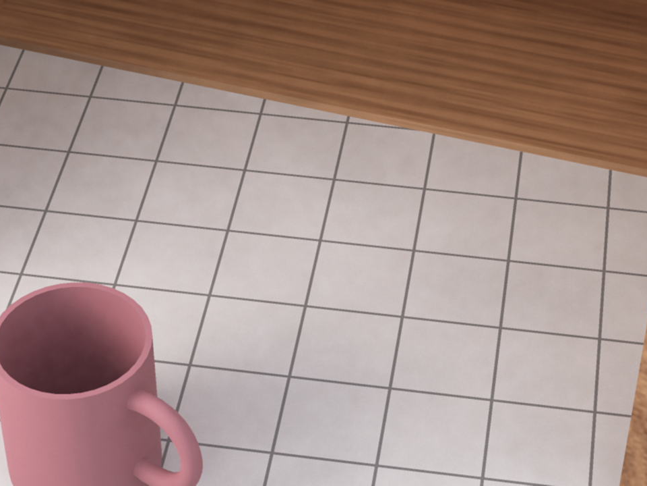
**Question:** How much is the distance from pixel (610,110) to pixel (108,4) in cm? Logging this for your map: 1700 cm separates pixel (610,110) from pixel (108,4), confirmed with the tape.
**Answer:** That 1700 cm doesn't fit this picture. I'd estimate 31.5 cm.

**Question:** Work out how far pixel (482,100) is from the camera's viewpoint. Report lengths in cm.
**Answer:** About 110.1 cm.

